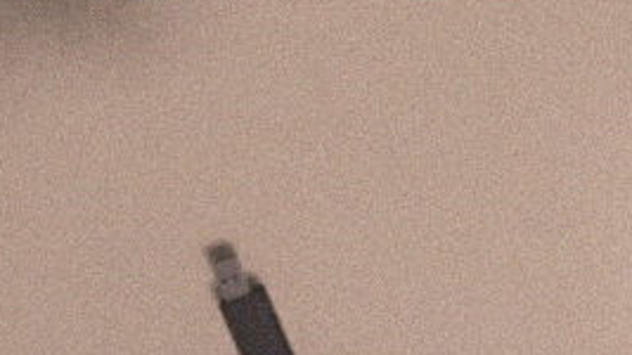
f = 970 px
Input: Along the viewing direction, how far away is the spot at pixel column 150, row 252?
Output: Around 30.6 cm.
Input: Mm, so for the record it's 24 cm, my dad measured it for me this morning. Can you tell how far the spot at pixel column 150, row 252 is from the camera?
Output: From what you told me, 24 cm.
